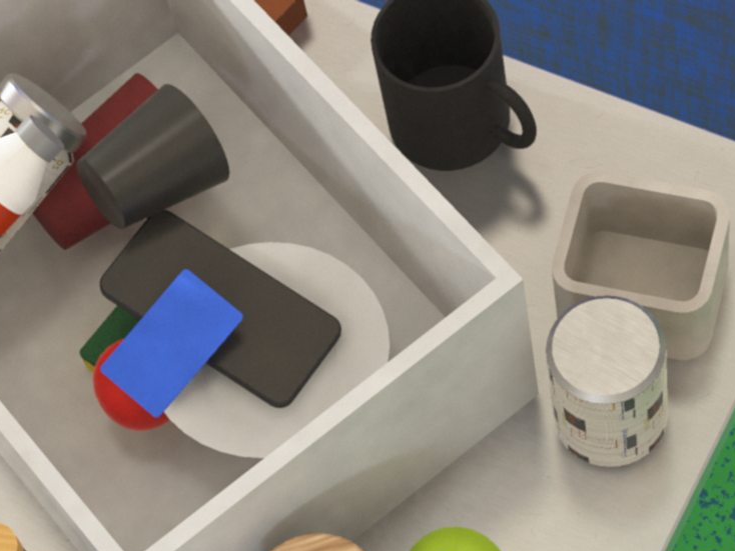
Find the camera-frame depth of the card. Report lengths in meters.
1.63 m
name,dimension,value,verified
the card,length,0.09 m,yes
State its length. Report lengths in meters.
0.09 m
